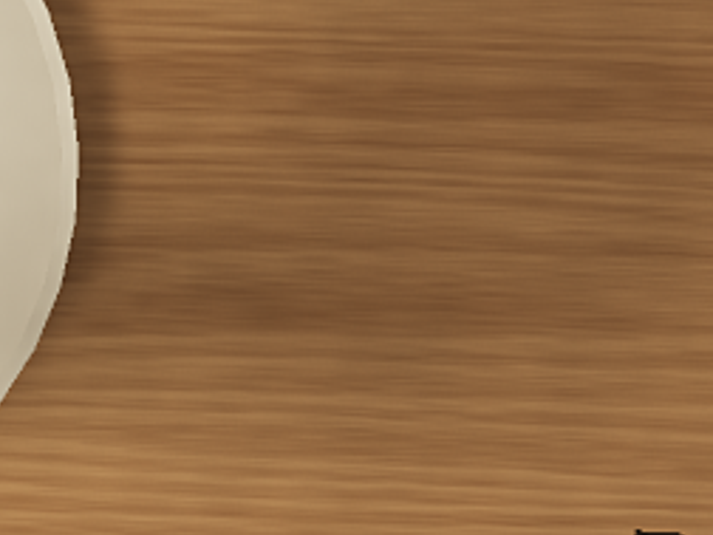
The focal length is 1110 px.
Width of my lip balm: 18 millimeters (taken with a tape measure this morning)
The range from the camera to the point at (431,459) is 238 millimeters.
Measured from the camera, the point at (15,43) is 210 millimeters away.
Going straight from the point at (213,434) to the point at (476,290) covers 64 millimeters.
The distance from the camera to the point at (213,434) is 238 millimeters.
